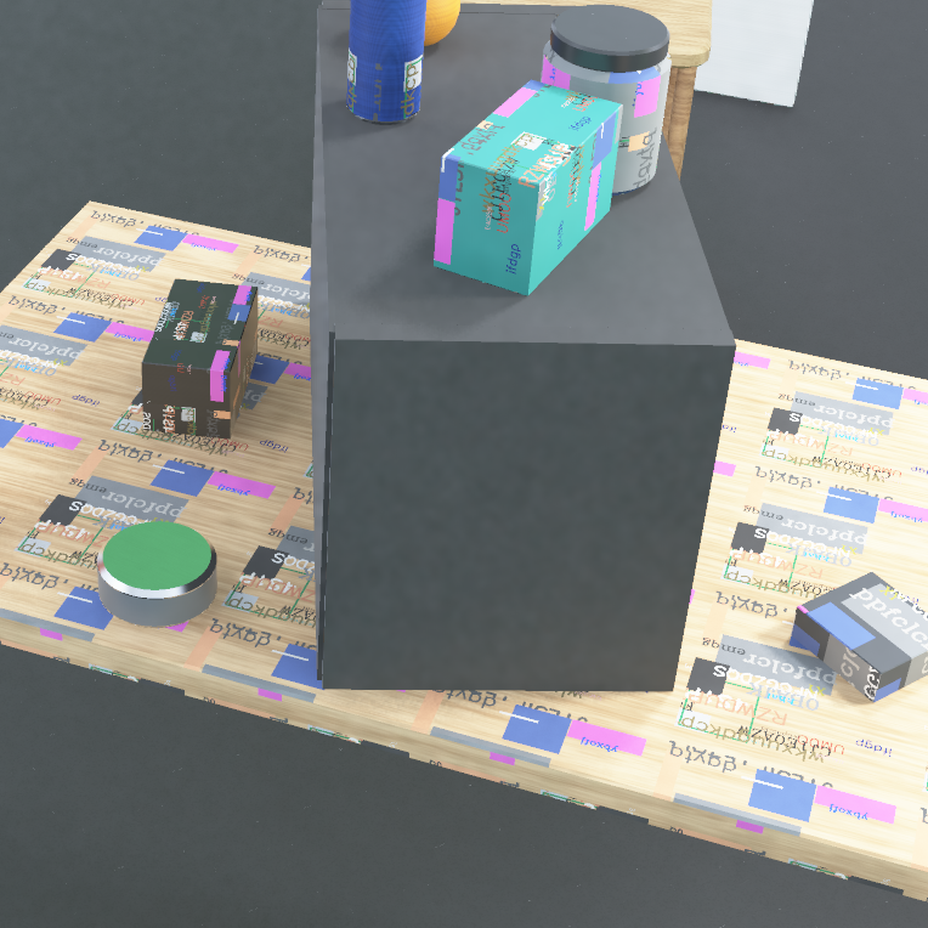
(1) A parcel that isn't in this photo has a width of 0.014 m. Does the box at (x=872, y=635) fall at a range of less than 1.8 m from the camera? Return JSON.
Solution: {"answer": true}
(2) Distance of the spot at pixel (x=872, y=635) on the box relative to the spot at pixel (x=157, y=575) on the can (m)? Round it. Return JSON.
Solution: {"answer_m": 0.5}
